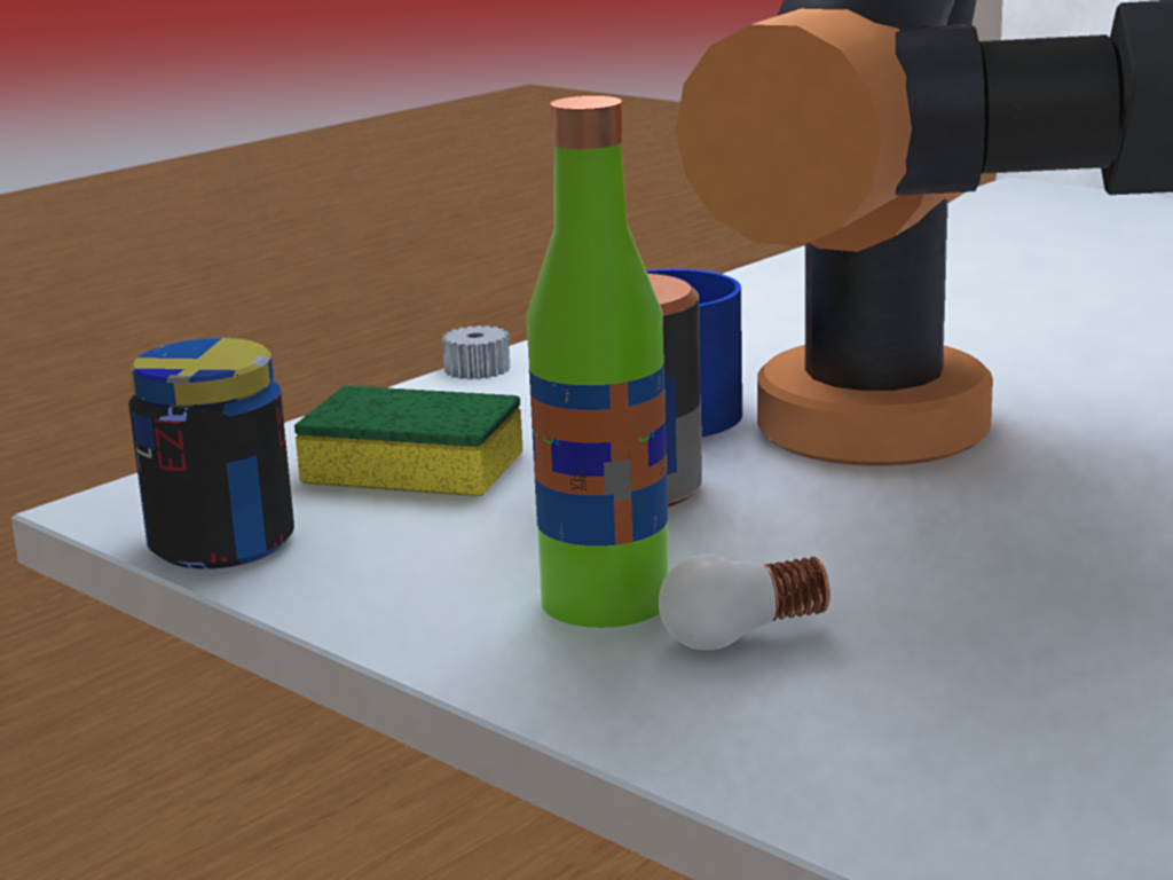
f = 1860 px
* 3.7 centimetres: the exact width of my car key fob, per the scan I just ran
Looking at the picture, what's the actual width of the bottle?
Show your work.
Depth ≈ 81.1 cm
Edges: (529, 365), (662, 358)
Span in pixels = sqrt((662 - 529)^2 + (365 - 358)^2) = 133 px
Physical span = depth * span in pixels / focal length = 81.1 * 133 / 1860 = 5.8 cm
